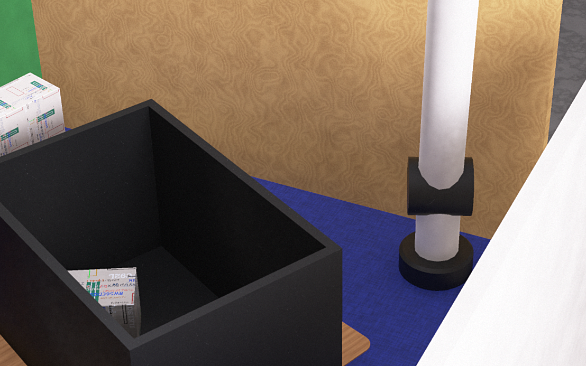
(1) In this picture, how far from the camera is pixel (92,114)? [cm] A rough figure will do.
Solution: approximately 217cm
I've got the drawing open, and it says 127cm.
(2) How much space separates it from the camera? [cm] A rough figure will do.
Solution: 127cm
